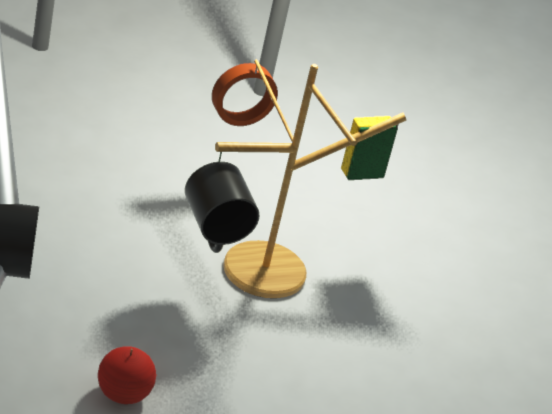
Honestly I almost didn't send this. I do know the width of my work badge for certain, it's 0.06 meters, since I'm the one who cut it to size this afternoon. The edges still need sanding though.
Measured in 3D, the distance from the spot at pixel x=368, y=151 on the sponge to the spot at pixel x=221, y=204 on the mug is 0.22 meters.
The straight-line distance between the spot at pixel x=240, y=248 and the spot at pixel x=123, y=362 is 0.38 meters.
